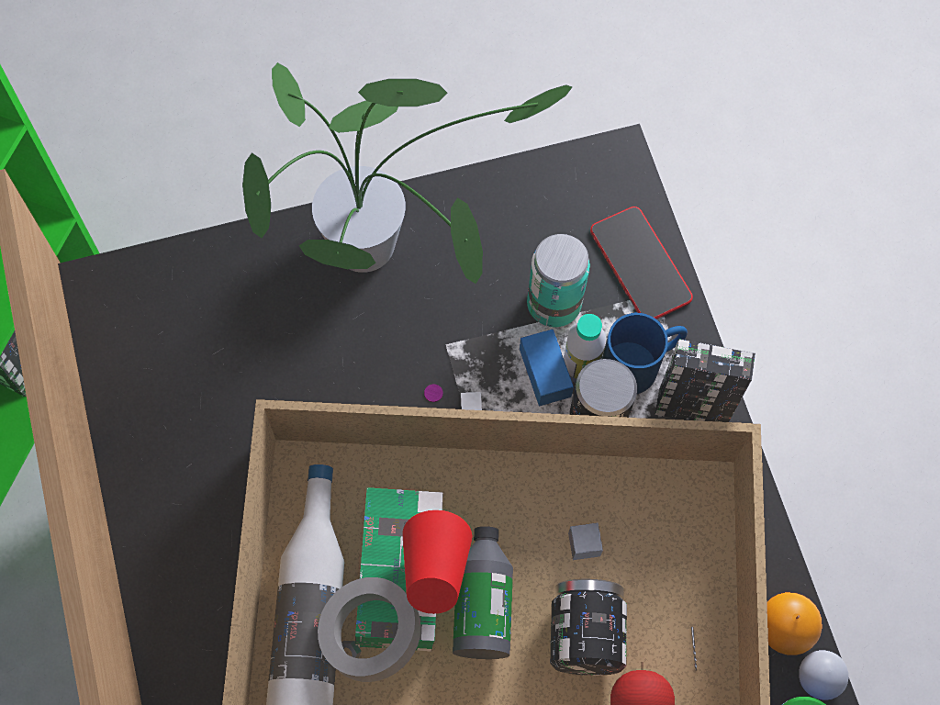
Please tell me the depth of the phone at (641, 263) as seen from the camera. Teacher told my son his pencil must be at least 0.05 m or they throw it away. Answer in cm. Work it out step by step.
Real size ≈ 7.7 cm
Edges: (617, 278), (665, 249)
Size in the image = √((665 − 617)² + (278 − 249)²) = 56 px
Focal length ≈ 1400 px
Depth = focal length × real size / size in the image = 1400 × 7.7 / 56 = 192.5 cm
